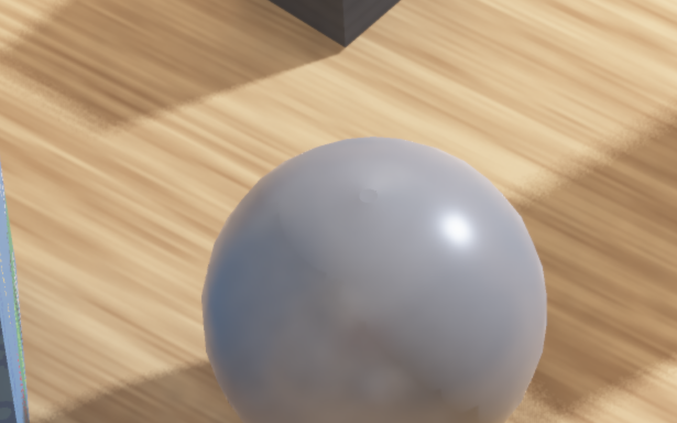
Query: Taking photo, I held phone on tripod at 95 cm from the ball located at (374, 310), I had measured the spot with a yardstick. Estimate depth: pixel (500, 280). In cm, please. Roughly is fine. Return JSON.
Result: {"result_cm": 96}
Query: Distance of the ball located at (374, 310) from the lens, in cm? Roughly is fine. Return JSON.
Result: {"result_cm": 95}
